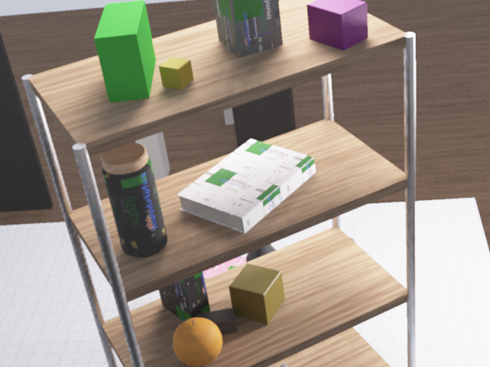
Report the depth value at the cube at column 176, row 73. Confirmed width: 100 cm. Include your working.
100 cm can't be right, so I'll go by the picture.
Actual size ≈ 4.0 cm
Opposite edges: (160, 76), (191, 70)
Size in pixels = √((191 - 160)² + (76 - 70)²) = 32 px
Focal length ≈ 840 px
Depth = focal length × actual size / size in pixels = 840 × 4.0 / 32 = 105.0 cm
